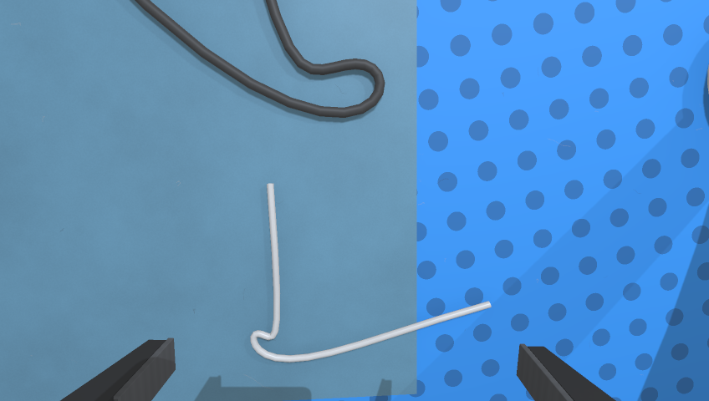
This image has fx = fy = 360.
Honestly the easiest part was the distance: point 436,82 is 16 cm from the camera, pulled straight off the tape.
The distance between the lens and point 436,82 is 16 cm.
